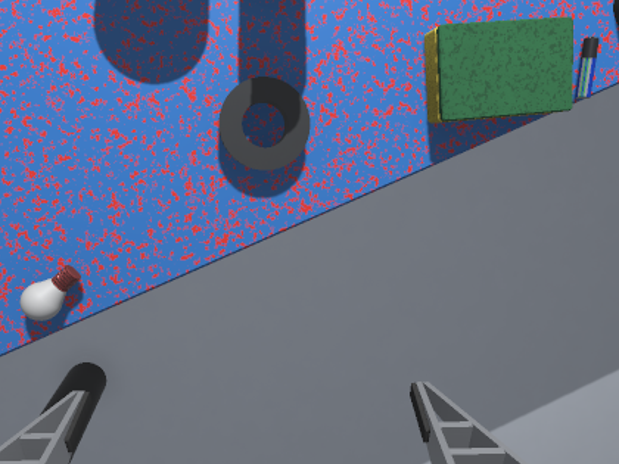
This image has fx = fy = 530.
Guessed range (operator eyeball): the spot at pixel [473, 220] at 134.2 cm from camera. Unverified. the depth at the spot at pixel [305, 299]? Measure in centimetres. 128.3 cm
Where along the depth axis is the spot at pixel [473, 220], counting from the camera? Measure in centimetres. 133.2 cm
